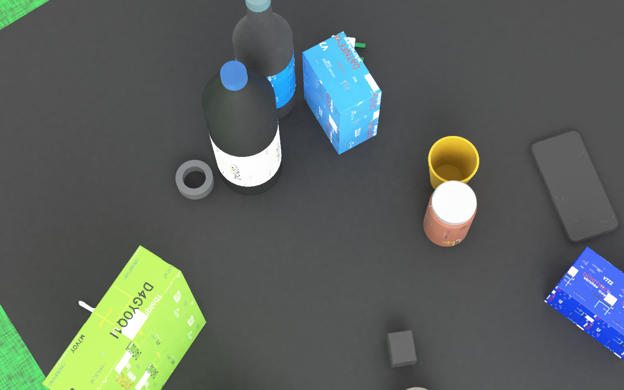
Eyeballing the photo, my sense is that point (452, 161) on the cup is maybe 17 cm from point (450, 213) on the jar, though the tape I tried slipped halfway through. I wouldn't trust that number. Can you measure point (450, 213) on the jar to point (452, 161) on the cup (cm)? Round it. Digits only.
14

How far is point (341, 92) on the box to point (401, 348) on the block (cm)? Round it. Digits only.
34

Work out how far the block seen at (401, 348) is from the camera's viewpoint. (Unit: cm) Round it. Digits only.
144

